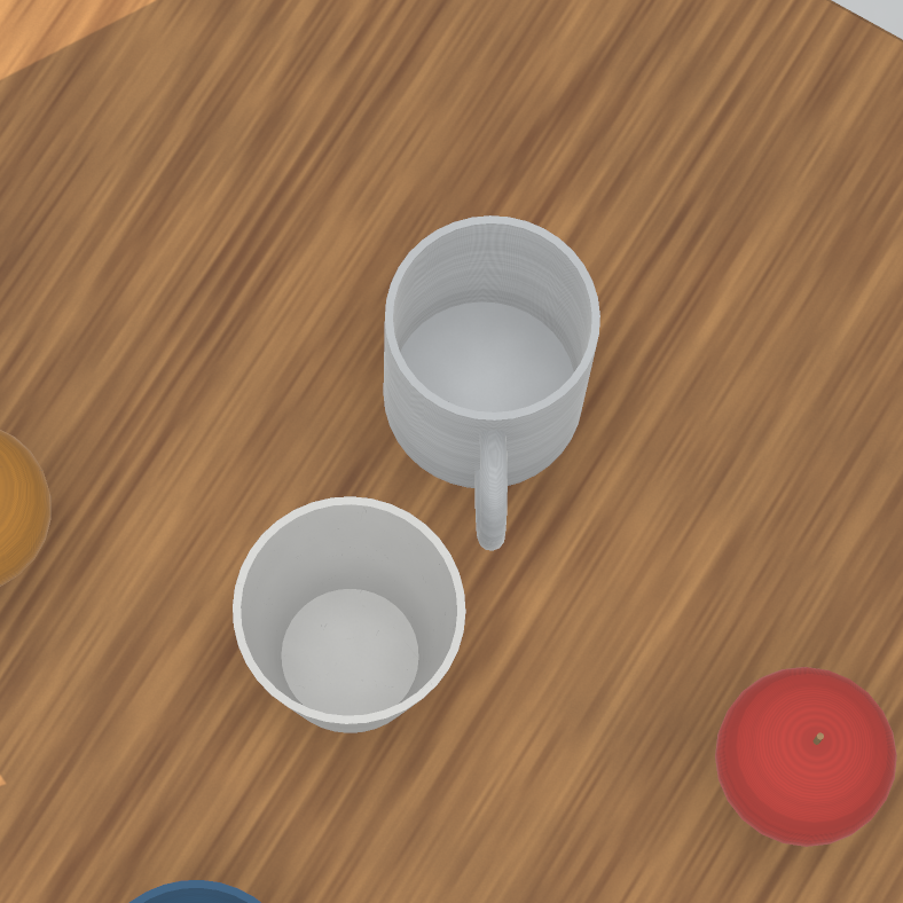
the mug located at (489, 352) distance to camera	1.28m.
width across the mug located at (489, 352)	0.08m.
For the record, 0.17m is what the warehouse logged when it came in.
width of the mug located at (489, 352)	0.17m.
